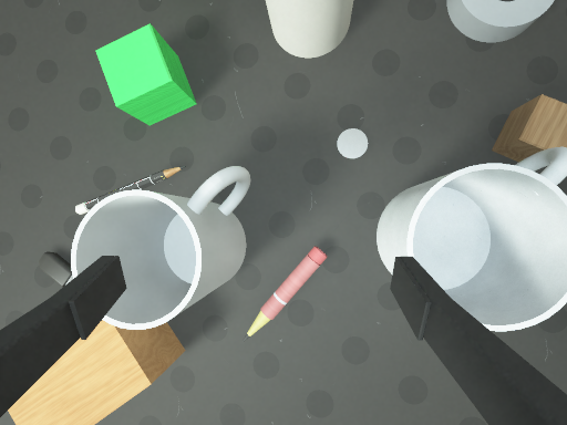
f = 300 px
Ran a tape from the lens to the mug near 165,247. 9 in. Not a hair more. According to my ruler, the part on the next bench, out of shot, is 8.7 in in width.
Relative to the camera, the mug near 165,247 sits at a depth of 9 in.
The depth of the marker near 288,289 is 8.2 in.
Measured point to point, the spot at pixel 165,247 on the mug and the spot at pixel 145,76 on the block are 4.7 in apart.
